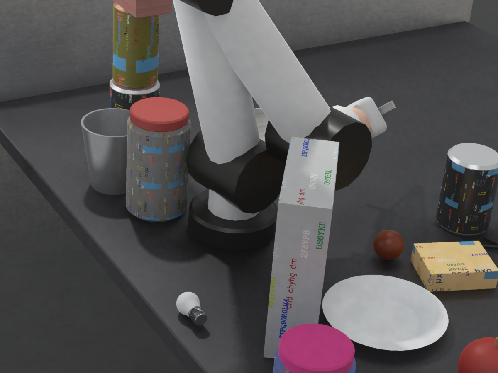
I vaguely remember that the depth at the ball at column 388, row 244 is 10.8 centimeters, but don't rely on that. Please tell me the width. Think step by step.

Depth ≈ 138.9 cm
Edges: (373, 244), (403, 244)
Size in pixels = 403 - 373 = 30 px
Focal length ≈ 1070 px
True size = depth · size in pixels / focal length = 138.9 · 30 / 1070 = 3.9 cm
